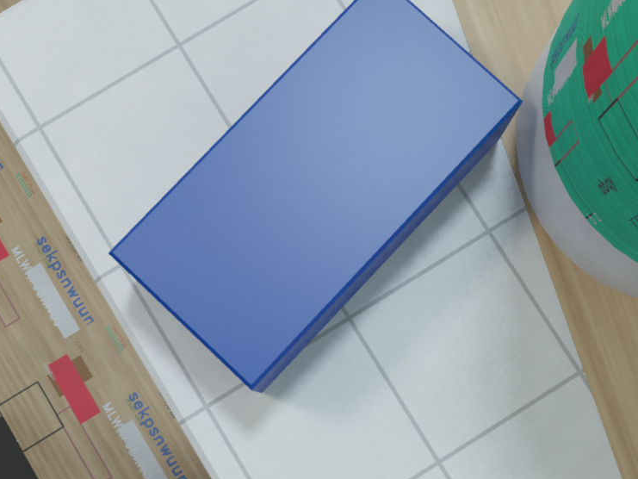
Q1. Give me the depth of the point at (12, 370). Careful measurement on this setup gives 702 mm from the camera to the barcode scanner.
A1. Approximately 1075 mm

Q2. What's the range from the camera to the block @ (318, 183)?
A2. Approximately 274 mm

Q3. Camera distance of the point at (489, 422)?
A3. Approximately 309 mm

